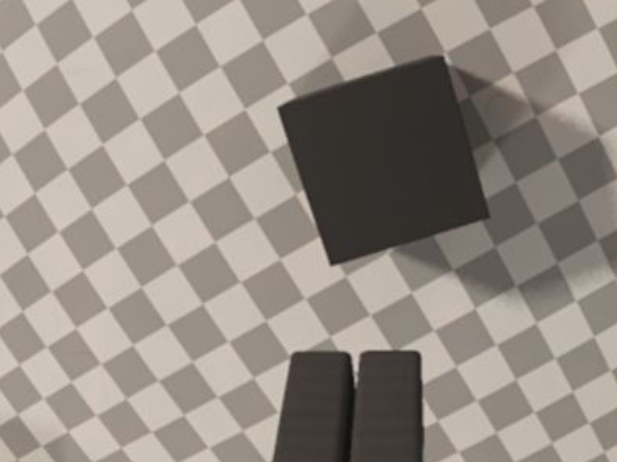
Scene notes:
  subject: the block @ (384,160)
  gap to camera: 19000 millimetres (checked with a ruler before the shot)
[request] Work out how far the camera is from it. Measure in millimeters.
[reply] I think there's been a mix-up: it looks like 142 millimetres, not 19000 millimetres.
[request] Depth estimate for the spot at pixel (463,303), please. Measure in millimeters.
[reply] 185 millimetres
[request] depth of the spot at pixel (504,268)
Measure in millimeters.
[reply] 182 millimetres
